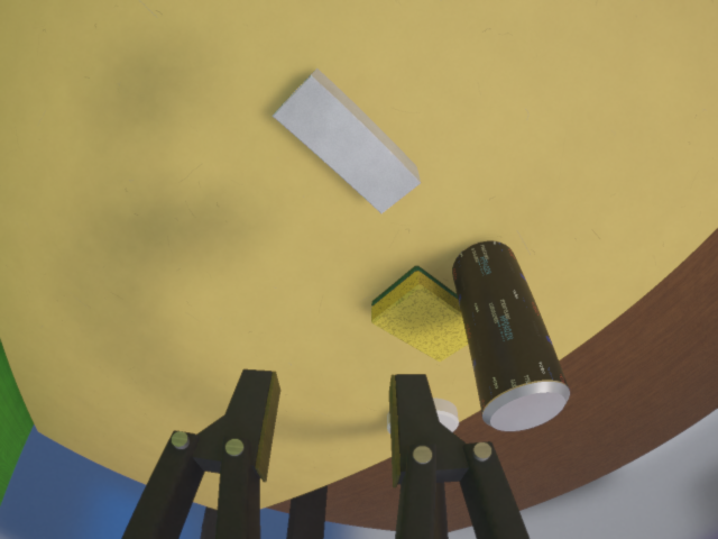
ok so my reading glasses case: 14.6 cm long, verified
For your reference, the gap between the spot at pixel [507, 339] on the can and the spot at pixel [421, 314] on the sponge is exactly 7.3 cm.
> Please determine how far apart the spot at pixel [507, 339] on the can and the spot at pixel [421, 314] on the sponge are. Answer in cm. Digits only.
7.3
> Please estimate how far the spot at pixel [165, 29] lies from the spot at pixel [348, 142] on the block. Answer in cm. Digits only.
10.4
